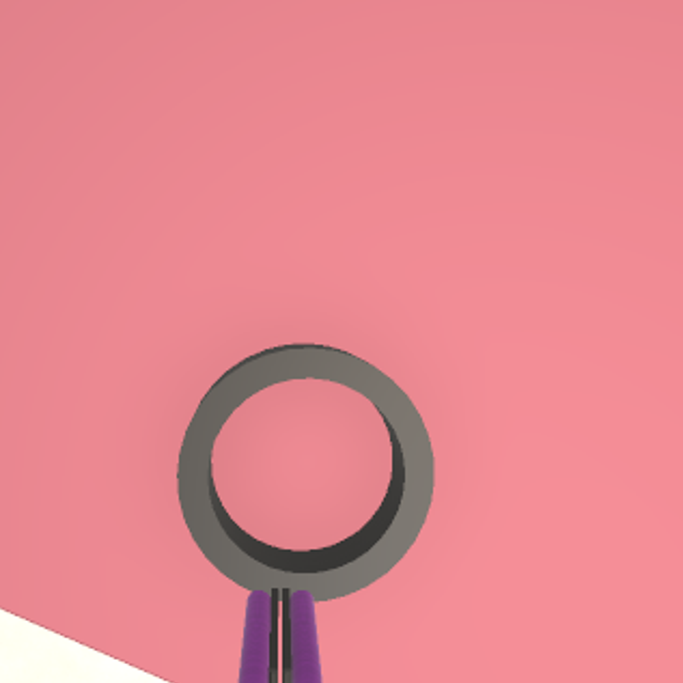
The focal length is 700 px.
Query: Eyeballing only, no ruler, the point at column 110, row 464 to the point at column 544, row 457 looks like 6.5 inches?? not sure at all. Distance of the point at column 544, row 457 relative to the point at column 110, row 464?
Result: 7.2 inches
